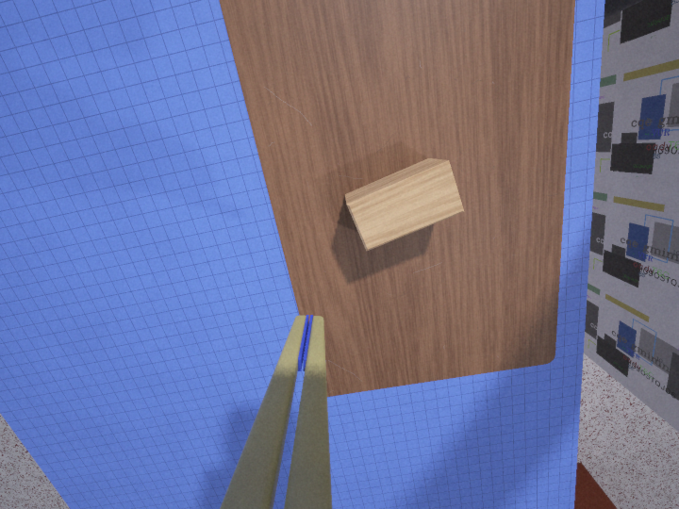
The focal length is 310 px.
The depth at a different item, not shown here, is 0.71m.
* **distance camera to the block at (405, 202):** 0.191m.
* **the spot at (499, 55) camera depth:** 0.205m.
